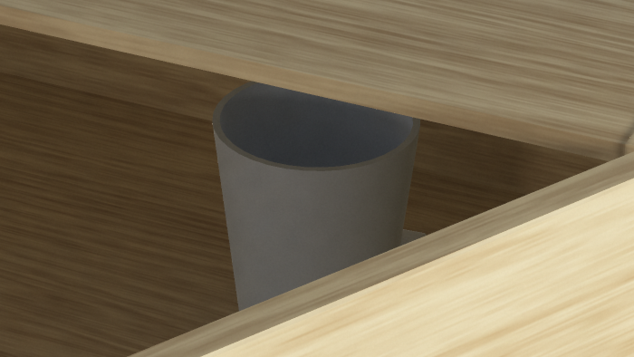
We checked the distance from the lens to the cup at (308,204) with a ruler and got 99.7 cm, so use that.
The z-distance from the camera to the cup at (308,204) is 99.7 cm.
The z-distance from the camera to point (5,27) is 128.1 cm.
